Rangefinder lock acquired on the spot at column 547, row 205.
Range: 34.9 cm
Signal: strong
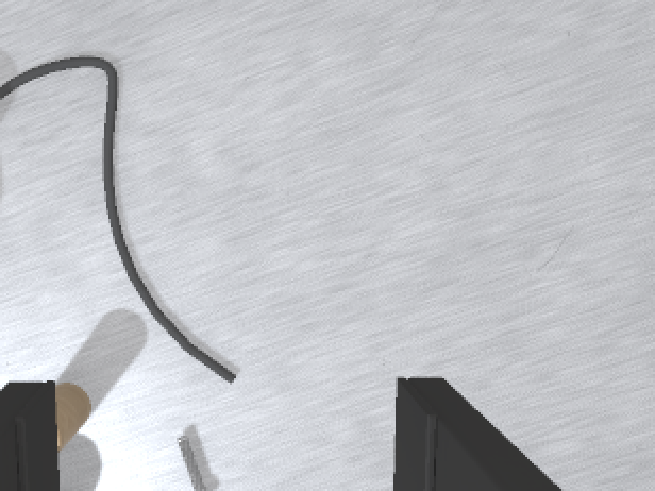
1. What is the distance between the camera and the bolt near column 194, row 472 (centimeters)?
34.3
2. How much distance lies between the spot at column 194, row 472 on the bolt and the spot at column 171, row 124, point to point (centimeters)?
17.9
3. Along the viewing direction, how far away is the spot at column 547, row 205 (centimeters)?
34.9
